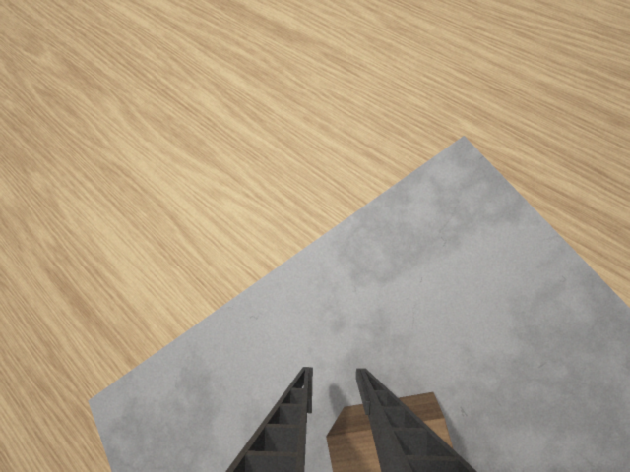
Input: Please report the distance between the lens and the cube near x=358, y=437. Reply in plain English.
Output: I'd estimate 0.131 metres.
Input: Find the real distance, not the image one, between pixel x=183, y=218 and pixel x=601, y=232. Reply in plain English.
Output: It comes to 0.237 metres.
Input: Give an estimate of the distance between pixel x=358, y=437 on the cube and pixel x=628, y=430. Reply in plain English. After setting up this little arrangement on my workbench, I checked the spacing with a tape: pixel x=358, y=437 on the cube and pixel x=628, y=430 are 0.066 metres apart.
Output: 0.066 metres
